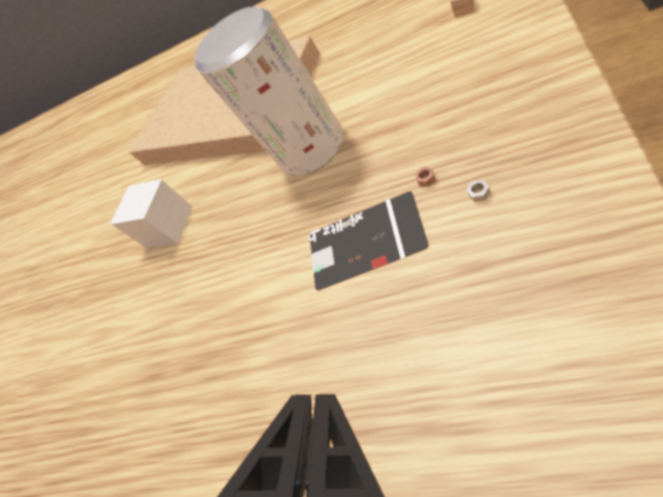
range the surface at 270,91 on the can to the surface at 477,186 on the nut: 159 mm.
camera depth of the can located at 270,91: 333 mm.
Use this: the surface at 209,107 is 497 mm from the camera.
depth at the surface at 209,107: 497 mm.
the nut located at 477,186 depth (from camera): 310 mm.
